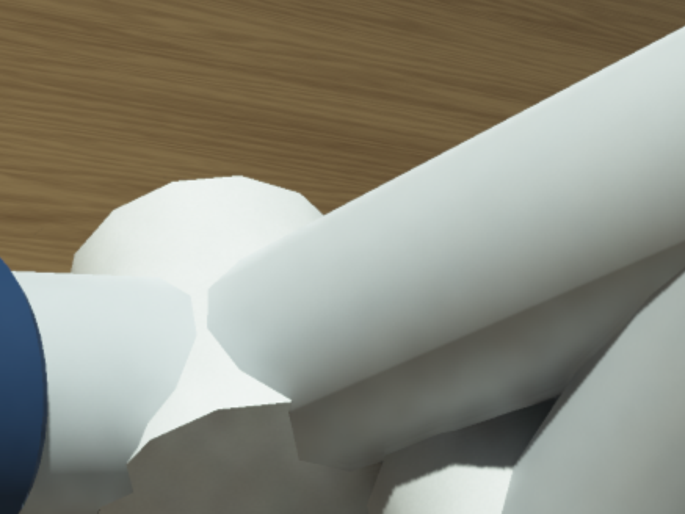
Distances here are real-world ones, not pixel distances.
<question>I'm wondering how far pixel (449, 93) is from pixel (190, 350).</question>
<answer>600 mm</answer>
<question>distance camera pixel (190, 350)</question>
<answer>461 mm</answer>
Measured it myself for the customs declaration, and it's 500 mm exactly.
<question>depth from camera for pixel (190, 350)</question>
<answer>500 mm</answer>
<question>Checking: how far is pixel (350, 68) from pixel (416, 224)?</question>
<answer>656 mm</answer>
